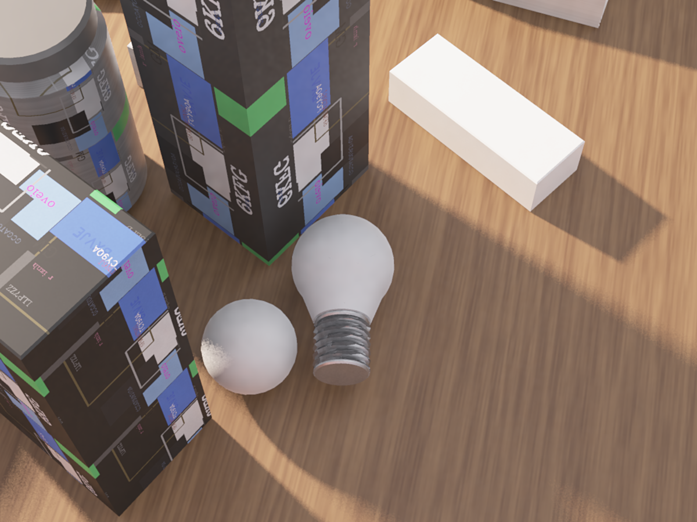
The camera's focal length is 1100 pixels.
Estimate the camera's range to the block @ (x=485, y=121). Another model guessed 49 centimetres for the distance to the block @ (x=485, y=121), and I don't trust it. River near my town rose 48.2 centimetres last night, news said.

54.9 centimetres

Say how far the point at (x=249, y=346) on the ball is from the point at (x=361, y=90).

13 centimetres

